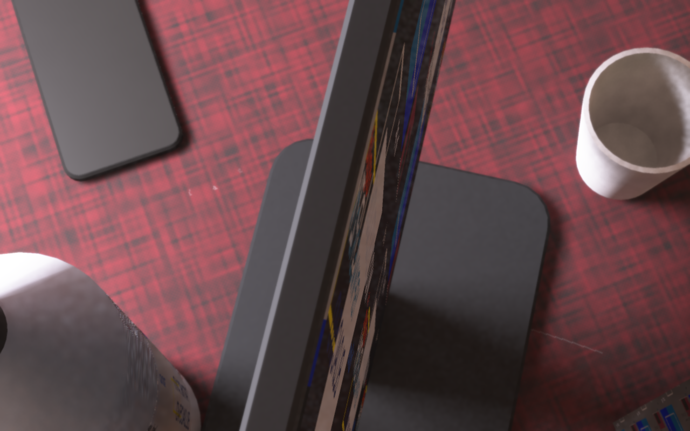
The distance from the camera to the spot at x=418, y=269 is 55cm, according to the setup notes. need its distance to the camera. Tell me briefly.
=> 55cm from the camera.
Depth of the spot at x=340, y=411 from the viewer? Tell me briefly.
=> The camera is 26cm from the spot at x=340, y=411.
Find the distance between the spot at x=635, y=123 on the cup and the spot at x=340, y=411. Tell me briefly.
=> It comes to 35cm.
